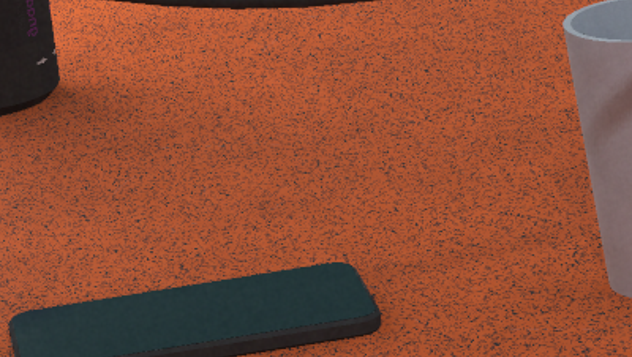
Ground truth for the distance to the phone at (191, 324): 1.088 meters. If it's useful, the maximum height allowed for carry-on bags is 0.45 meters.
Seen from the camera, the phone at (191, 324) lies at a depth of 1.088 meters.
